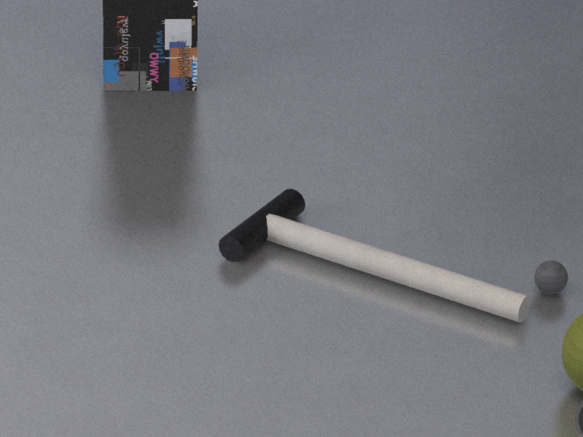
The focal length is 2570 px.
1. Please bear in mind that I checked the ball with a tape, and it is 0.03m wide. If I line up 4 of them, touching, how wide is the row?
0.12m
